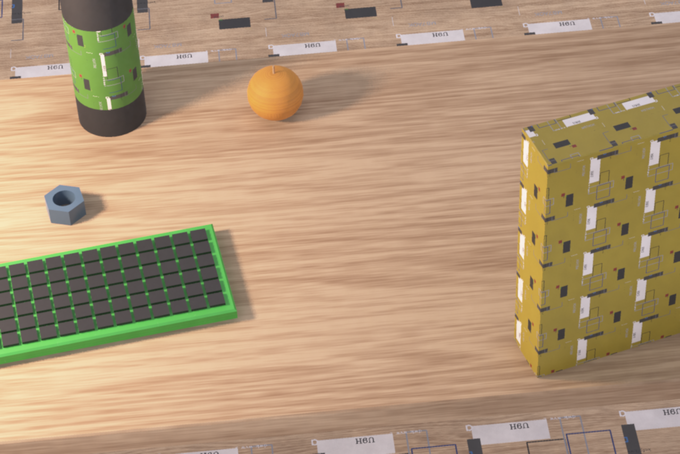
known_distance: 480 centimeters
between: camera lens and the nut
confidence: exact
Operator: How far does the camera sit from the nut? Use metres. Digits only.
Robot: 4.8
